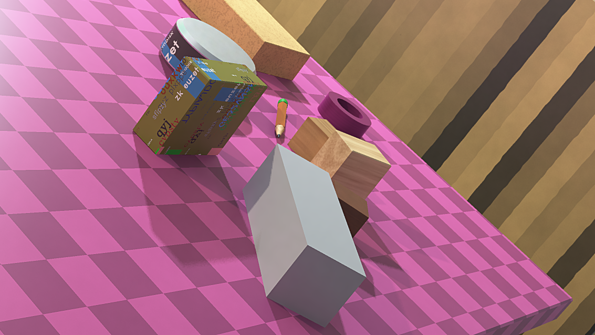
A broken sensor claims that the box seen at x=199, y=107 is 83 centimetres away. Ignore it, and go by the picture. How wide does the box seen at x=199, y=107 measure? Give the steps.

Depth ≈ 91.7 cm
Opposite edges: (165, 154), (232, 63)
Size in the image = √((232 − 165)² + (154 − 63)²) = 113 px
Focal length ≈ 1240 px
True size = depth × size in the image ÷ focal length = 91.7 × 113 ÷ 1240 = 8.4 cm
